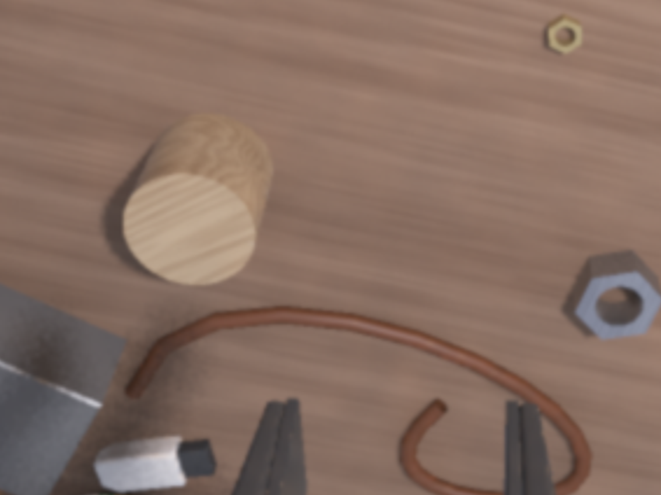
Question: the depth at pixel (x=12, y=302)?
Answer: Roughly 42.9 cm

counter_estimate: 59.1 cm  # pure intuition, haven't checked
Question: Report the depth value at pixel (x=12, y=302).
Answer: Roughly 42.9 cm

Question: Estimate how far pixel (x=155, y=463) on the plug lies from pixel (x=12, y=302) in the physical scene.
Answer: Roughly 8 cm

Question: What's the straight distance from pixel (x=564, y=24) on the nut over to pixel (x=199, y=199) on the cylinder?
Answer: Roughly 12 cm

